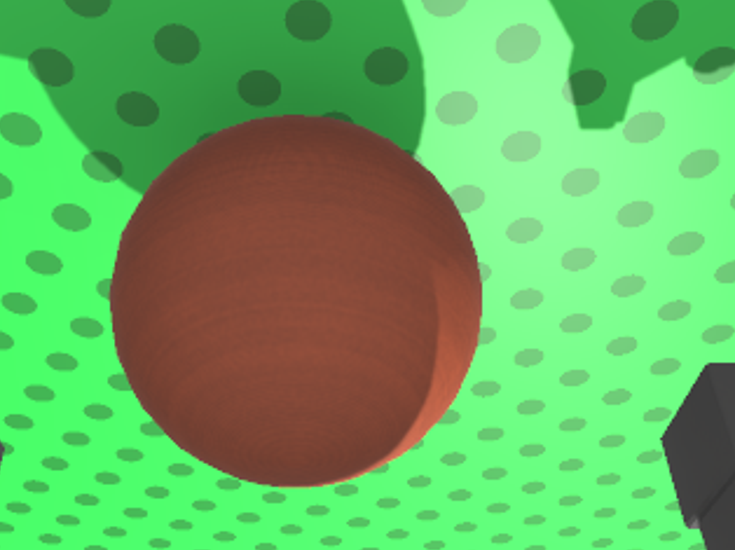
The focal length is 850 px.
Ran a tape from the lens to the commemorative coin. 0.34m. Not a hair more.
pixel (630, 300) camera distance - 0.18m.
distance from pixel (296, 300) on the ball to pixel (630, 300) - 0.1m.
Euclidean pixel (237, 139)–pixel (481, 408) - 0.11m.
